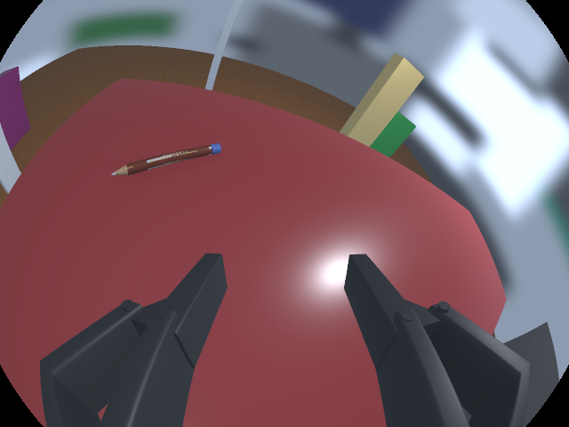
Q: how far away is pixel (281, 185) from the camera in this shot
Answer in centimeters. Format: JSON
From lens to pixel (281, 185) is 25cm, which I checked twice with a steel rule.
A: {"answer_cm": 25}
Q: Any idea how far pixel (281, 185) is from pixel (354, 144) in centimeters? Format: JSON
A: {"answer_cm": 30.2}
